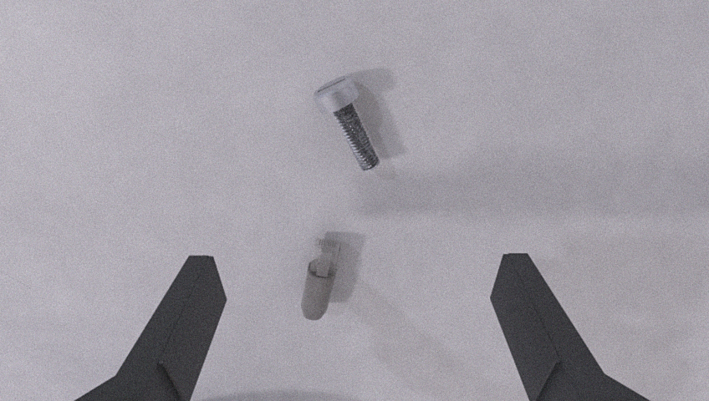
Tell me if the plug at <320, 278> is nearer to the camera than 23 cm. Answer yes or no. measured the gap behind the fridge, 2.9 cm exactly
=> yes
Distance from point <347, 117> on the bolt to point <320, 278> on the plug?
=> Roughly 7.7 cm in a straight line.
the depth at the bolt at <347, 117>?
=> Looks like 12.6 cm.
